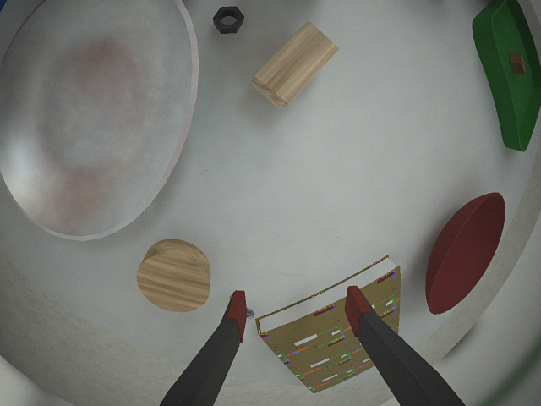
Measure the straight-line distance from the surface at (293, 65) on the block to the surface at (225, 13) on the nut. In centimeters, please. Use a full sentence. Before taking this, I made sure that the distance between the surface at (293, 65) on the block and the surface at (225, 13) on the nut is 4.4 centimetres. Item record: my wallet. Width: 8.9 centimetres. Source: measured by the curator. The direct distance between the surface at (293, 65) on the block and the surface at (225, 13) on the nut works out to 4.4 centimetres.
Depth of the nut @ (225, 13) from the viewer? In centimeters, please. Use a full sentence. The depth at the nut @ (225, 13) is 7.4 centimetres.
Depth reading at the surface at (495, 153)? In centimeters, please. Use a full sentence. The z-distance from the camera to the surface at (495, 153) is 13.8 centimetres.
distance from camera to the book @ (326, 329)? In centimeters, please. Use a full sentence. The book @ (326, 329) sits 13.5 centimetres from the camera.
